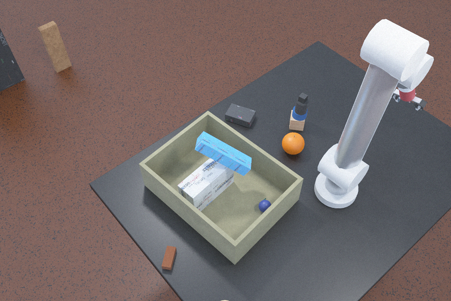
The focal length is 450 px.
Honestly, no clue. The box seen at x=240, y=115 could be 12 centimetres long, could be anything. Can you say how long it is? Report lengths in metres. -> approximately 0.1 m
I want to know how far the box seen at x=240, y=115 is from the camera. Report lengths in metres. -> approximately 1.62 m
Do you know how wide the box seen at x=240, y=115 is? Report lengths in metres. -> approximately 0.07 m
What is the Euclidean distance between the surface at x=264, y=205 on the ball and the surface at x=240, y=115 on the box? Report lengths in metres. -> approximately 0.38 m
